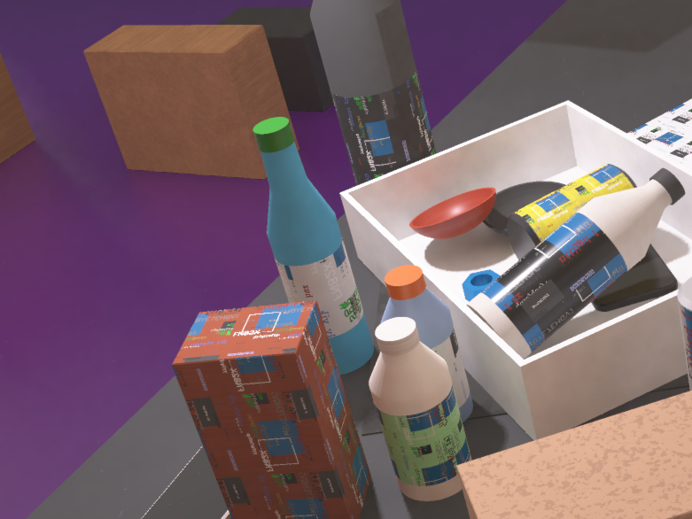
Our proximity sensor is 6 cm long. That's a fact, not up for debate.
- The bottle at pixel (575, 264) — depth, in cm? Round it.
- 106 cm
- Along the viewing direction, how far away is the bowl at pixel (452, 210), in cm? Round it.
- 131 cm
